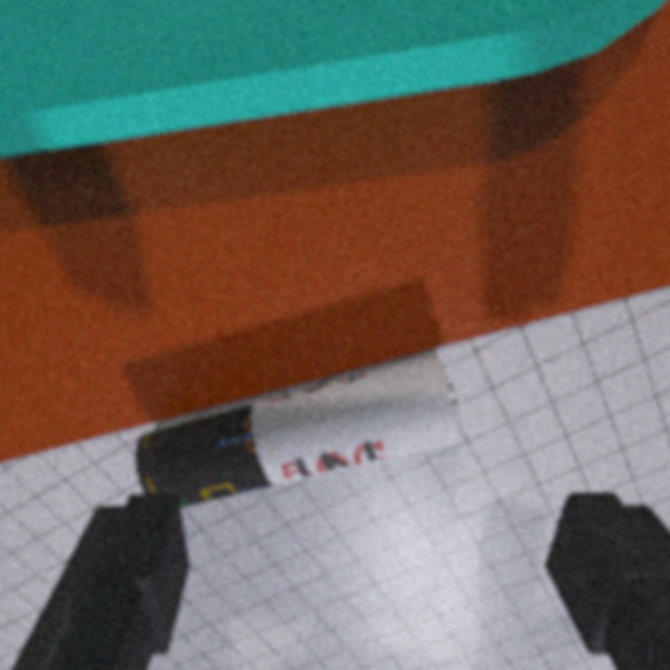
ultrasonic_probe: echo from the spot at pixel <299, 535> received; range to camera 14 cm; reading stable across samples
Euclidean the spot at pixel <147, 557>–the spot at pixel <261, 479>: 3.9 cm.
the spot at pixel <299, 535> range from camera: 14 cm.
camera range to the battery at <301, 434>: 10.7 cm.
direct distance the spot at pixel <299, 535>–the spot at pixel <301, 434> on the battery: 4.9 cm.
